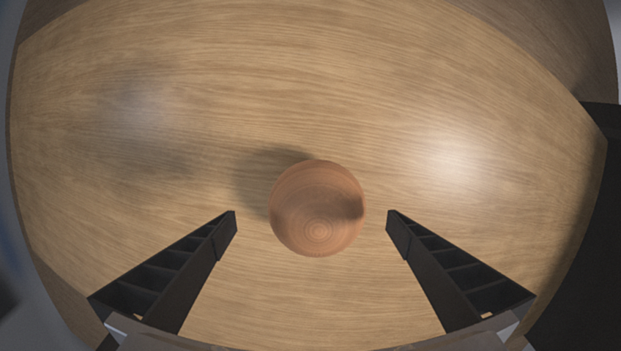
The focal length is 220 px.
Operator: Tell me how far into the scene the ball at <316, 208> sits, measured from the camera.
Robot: 0.118 m
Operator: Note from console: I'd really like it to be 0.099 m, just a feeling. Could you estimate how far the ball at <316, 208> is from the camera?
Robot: 0.118 m
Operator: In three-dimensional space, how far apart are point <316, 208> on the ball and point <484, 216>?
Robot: 0.202 m
